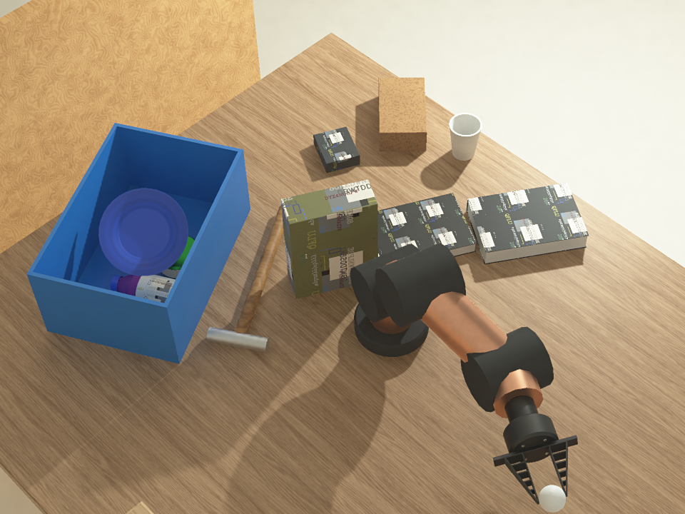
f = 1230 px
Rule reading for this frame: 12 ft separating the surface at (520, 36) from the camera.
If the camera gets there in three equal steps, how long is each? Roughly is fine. 4 ft
